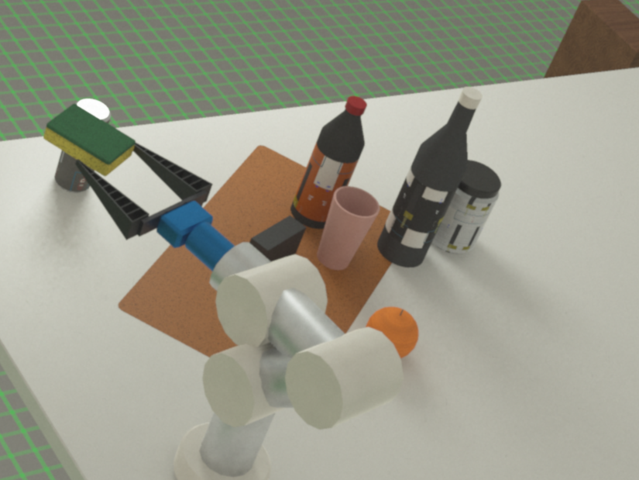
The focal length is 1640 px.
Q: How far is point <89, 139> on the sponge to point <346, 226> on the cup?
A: ~0.47 meters
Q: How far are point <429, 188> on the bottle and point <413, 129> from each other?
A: ~0.41 meters
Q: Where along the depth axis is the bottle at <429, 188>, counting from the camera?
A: ~2.39 meters
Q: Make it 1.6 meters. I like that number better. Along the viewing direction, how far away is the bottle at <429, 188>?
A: ~2.39 meters
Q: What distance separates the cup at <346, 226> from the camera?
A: ~2.36 meters
